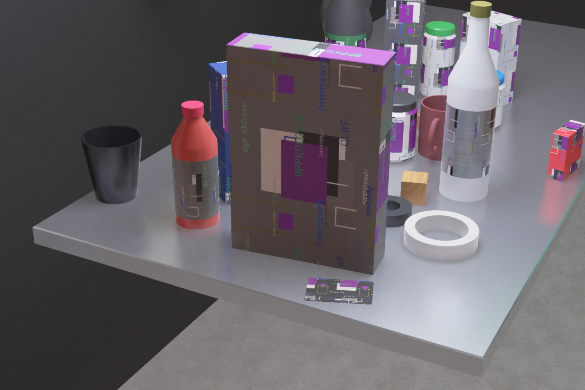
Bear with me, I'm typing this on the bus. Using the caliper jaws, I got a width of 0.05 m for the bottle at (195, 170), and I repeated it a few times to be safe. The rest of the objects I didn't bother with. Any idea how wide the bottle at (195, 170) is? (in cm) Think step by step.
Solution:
Actual size = 5.0 cm (given)
So the width is 5.0 cm.
